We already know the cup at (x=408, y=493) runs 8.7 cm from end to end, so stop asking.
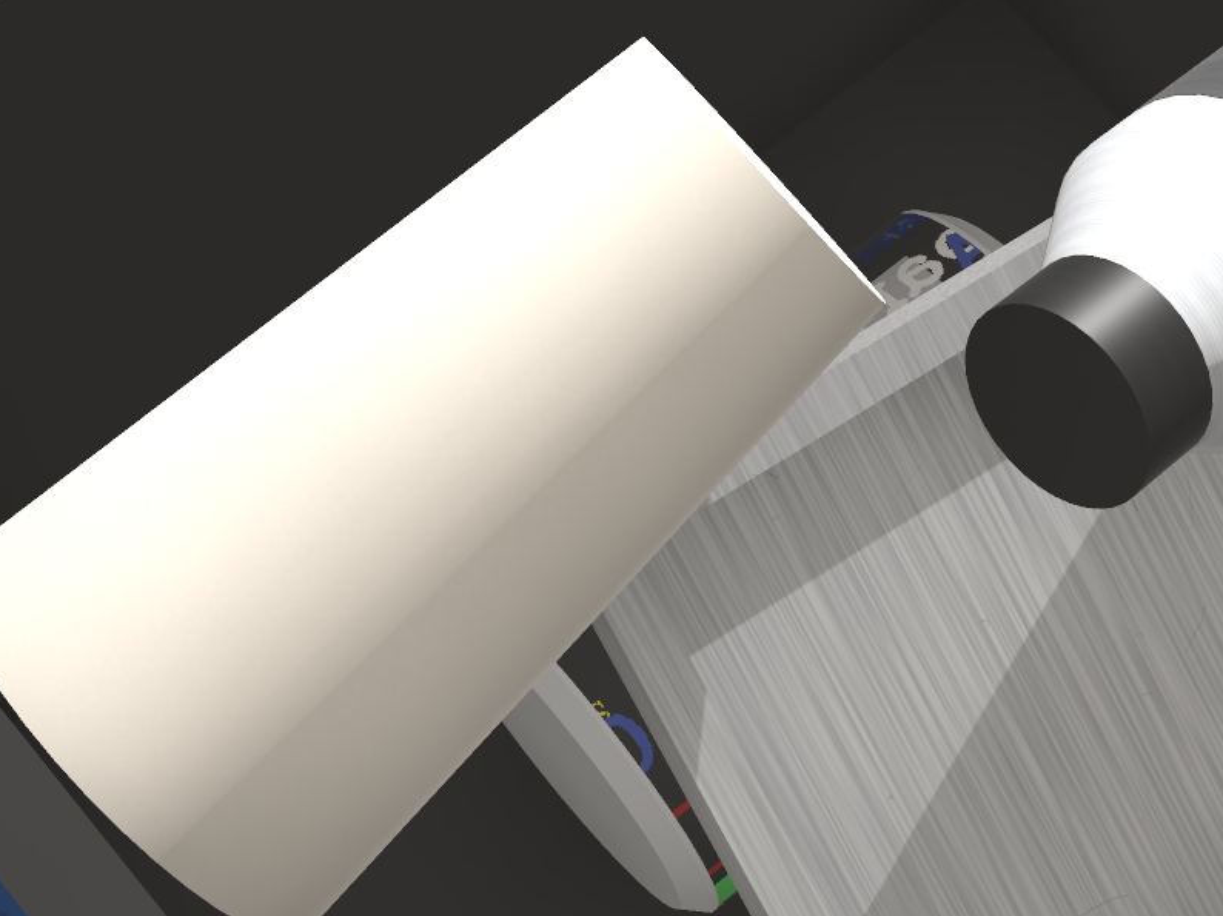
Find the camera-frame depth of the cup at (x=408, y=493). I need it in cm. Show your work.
Physical size ≈ 8.7 cm (your figure)
Edge pixels: (82, 790), (767, 168)
Size in pixels = √((767 - 82)² + (790 - 168)²) = 925 px
Focal length ≈ 3760 px
Depth = focal length × physical size / size in pixels = 3760 × 8.7 / 925 = 35.4 cm
